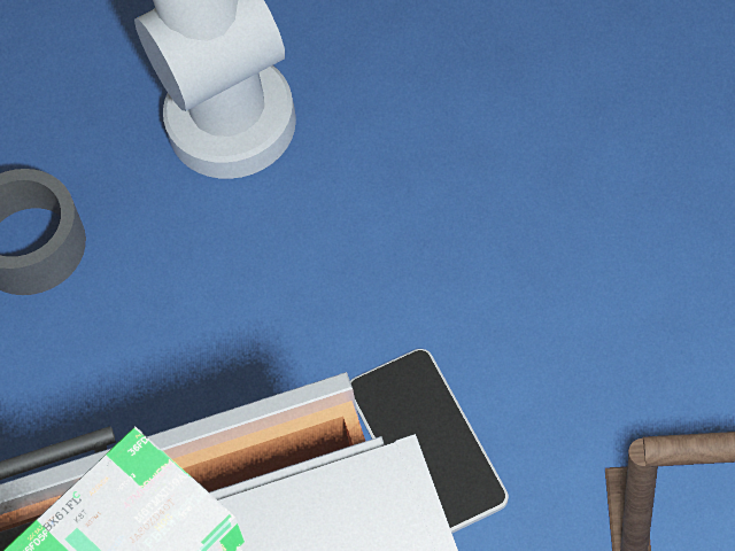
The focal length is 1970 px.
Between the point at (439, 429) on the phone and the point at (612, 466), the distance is 0.143 metres.
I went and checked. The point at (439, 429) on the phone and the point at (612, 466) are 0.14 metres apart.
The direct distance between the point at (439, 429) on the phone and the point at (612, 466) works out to 0.14 metres.
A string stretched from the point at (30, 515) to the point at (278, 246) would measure 0.559 metres.
